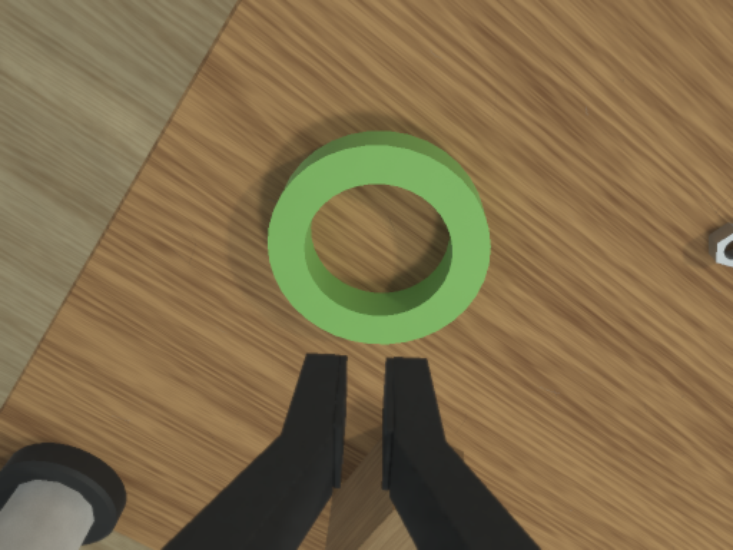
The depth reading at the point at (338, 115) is 11.6 in.
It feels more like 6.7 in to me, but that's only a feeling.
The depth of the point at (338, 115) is 11.6 in.
